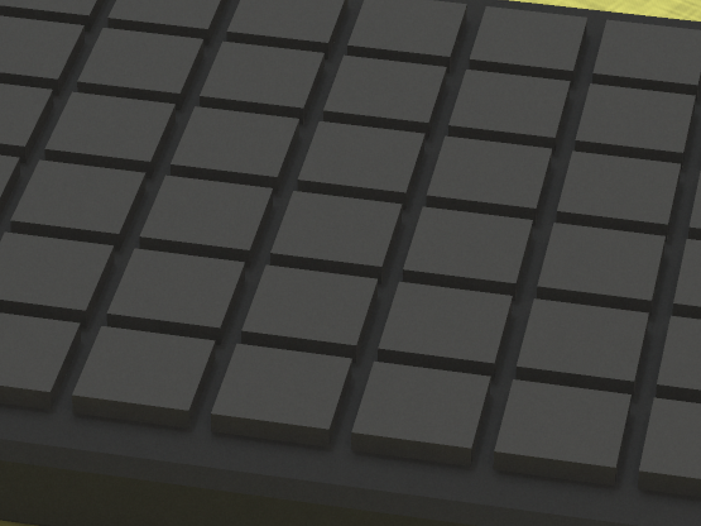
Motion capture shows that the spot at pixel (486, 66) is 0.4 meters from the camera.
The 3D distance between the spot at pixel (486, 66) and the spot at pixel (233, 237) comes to 0.044 meters.
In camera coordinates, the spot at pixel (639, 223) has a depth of 0.375 meters.
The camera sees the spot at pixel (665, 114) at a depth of 0.391 meters.
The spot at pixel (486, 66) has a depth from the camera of 0.4 meters.
